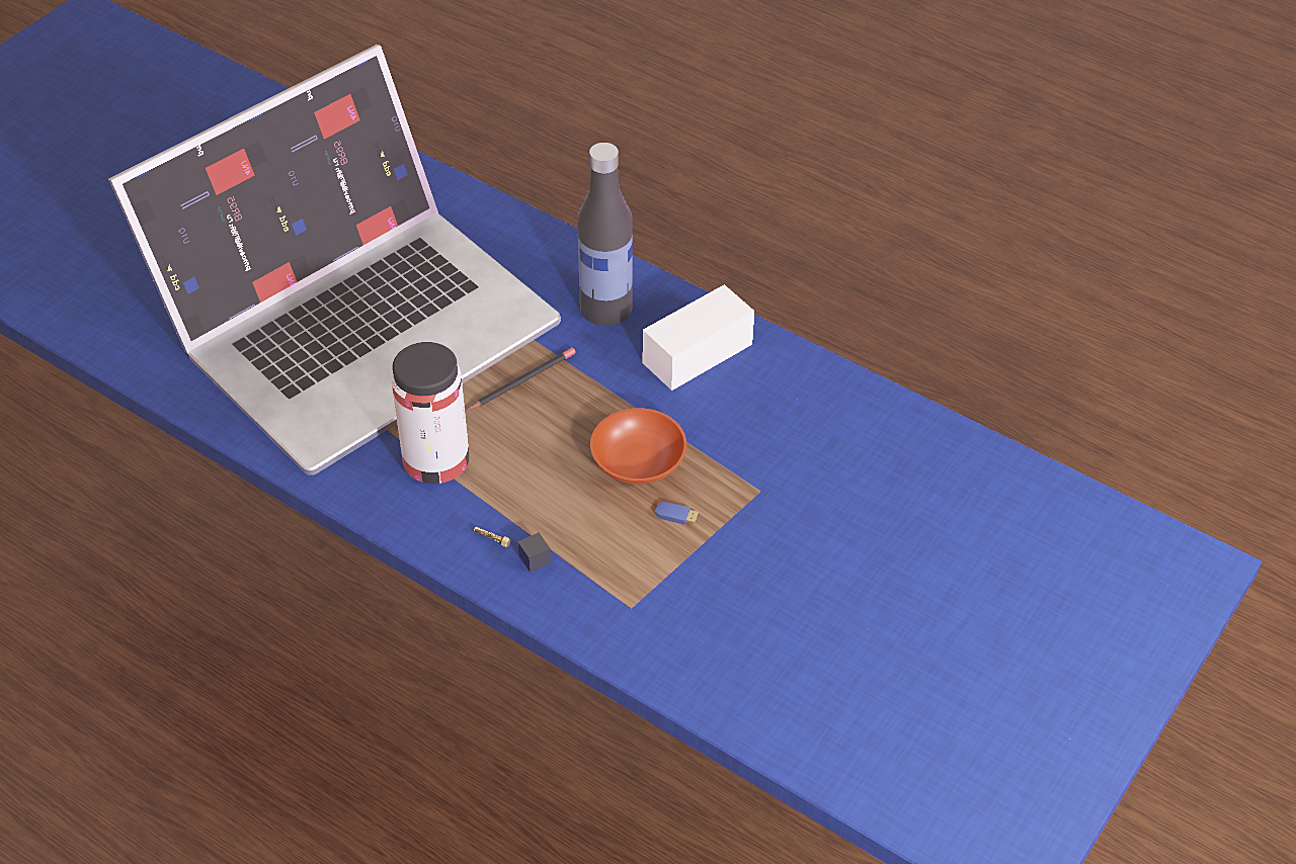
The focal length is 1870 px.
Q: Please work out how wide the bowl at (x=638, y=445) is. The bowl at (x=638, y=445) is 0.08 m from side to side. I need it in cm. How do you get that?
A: Physical size ≈ 8.0 cm (from the question)
So the width is 8.0 cm.
